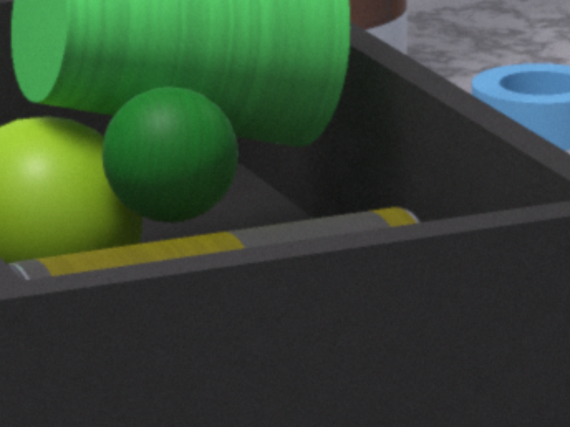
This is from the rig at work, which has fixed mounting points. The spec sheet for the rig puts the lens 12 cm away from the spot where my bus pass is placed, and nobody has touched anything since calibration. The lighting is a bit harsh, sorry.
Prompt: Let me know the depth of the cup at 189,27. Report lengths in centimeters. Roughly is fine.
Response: 106 cm.

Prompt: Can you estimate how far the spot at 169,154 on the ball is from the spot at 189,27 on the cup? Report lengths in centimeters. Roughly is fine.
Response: 5 cm.

